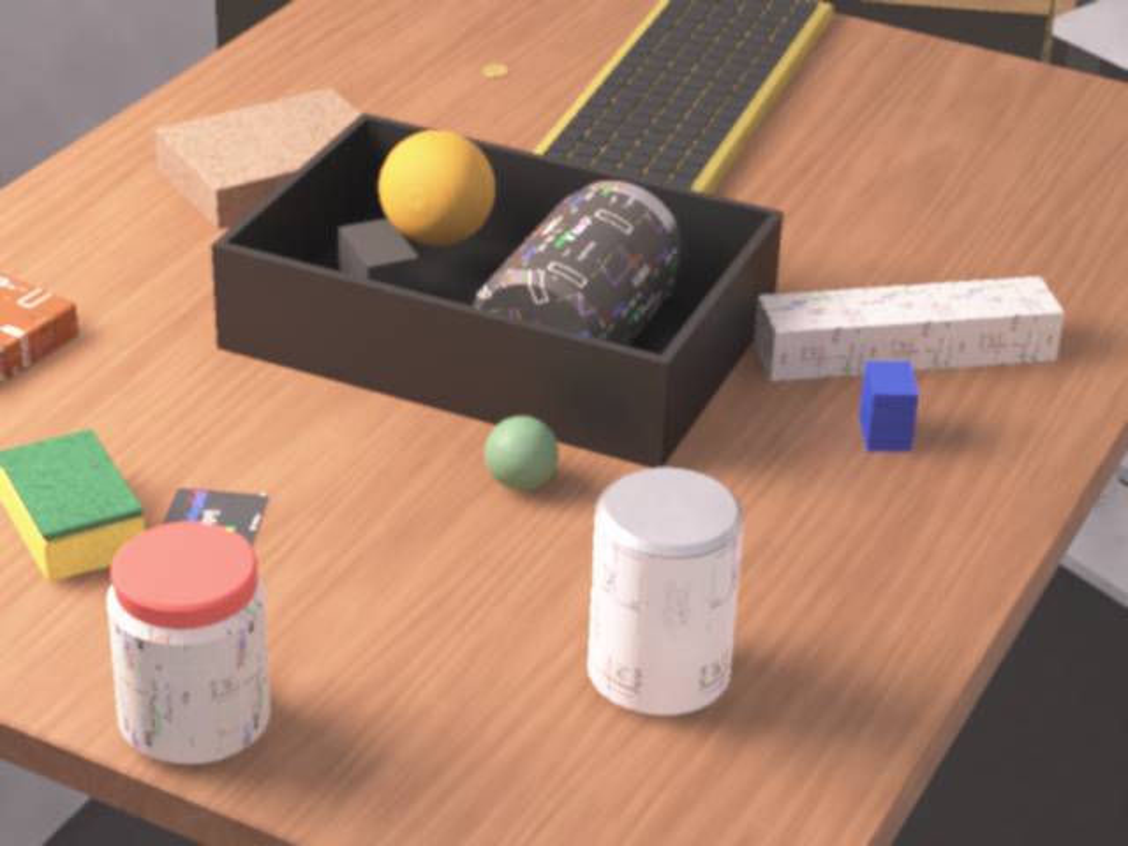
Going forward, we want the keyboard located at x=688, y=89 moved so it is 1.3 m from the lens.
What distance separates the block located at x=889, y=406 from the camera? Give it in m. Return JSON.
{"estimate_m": 1.443}
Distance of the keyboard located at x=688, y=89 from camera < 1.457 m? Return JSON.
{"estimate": false}
